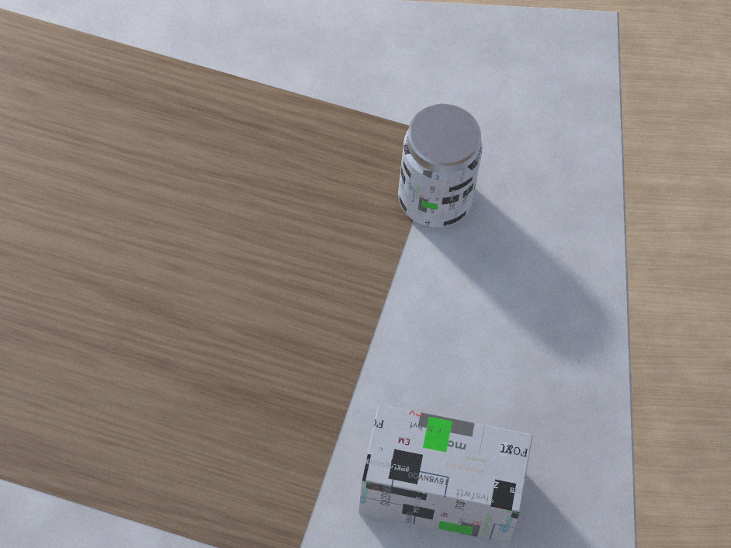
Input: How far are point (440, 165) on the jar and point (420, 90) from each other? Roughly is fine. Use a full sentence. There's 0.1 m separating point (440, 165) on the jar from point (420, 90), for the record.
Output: A string stretched from point (440, 165) on the jar to point (420, 90) would measure 0.1 m.
